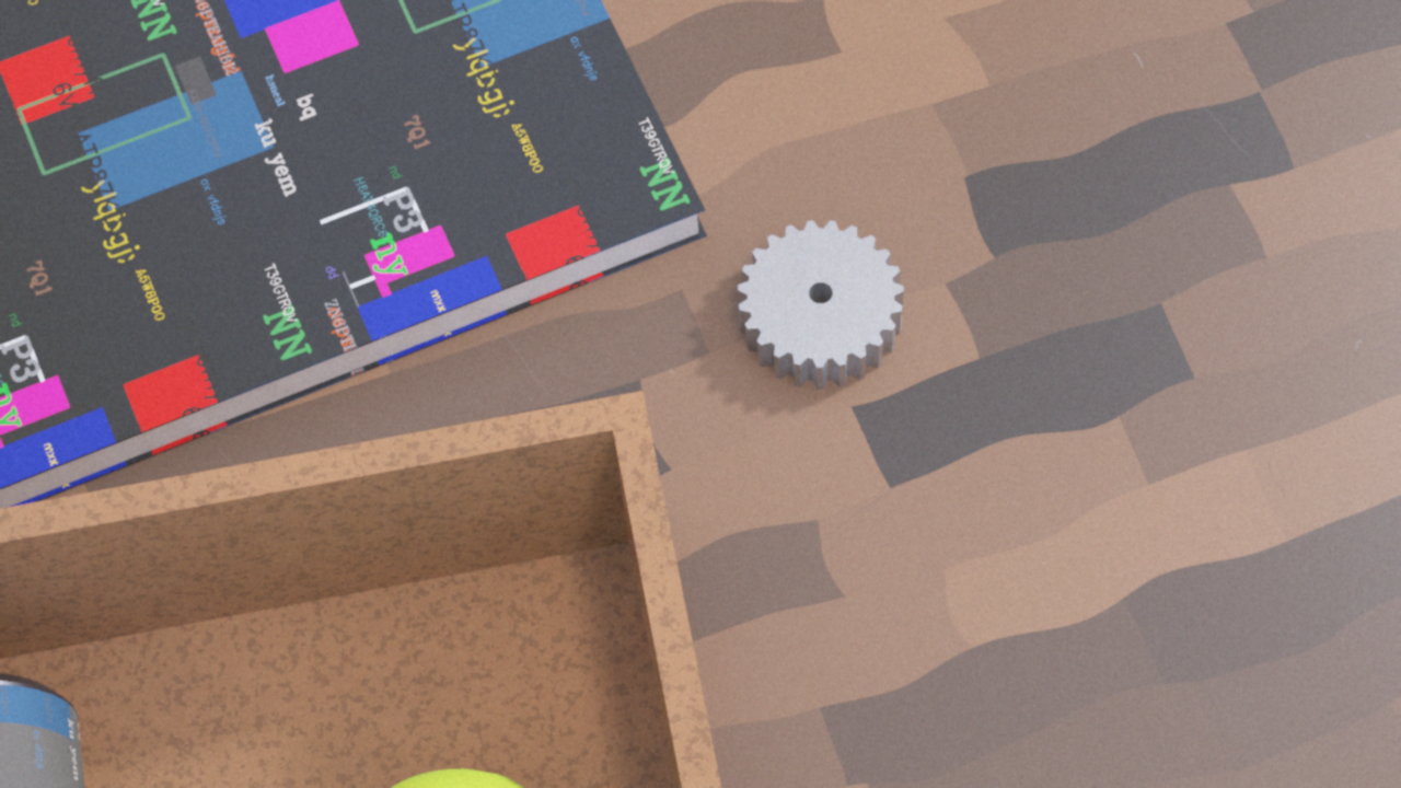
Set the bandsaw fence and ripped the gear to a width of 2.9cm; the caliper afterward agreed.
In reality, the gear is 2.9cm wide.
